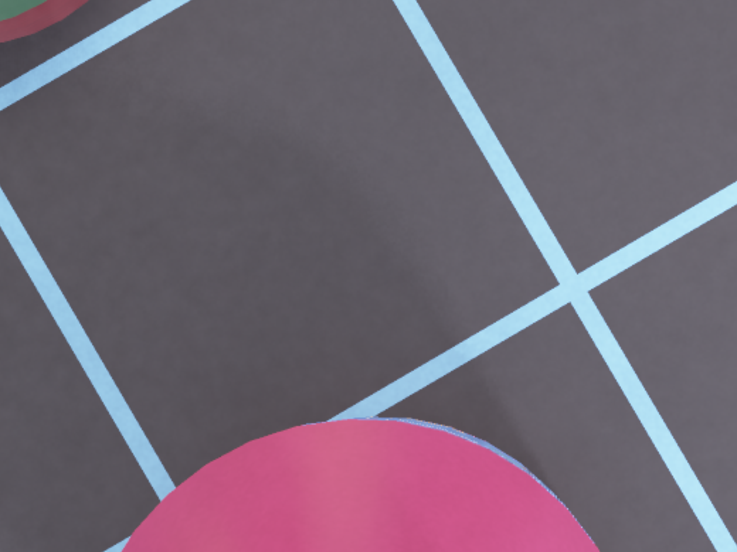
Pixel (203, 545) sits 254 millimetres from the camera.
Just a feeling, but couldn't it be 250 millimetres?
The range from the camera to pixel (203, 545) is 254 millimetres.
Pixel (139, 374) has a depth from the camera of 342 millimetres.
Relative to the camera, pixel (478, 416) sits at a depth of 340 millimetres.
